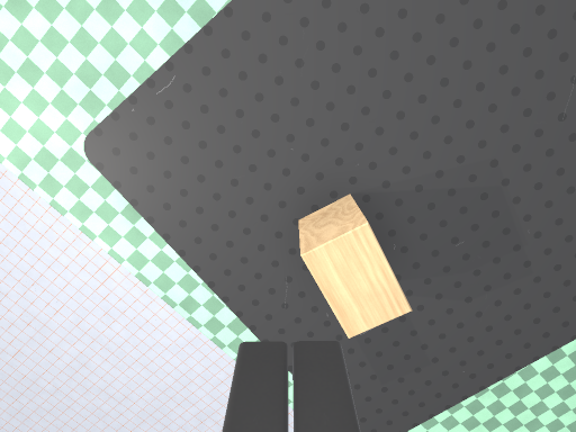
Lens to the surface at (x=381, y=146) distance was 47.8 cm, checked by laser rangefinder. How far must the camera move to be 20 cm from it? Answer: 27.8 cm.
